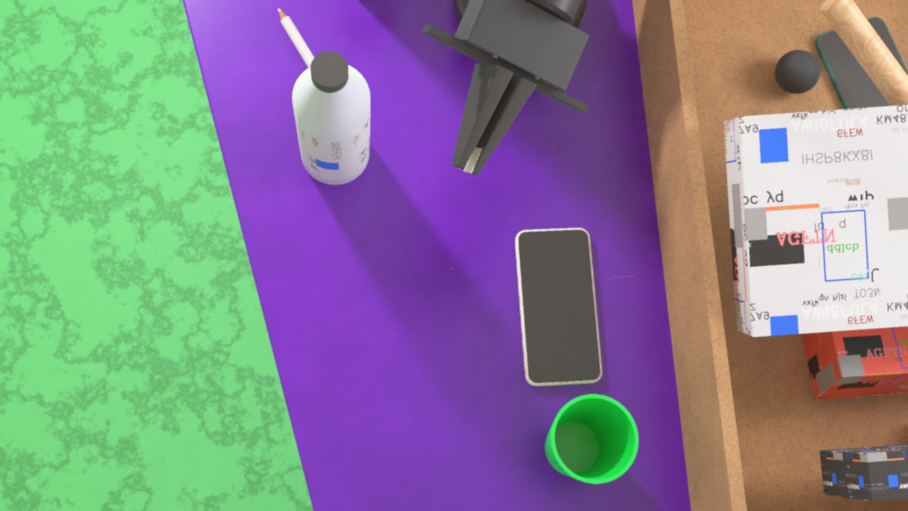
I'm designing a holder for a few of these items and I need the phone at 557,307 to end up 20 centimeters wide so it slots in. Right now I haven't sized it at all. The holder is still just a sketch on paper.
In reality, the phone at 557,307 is 7.1 centimeters wide.
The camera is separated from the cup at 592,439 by 105.8 centimeters.
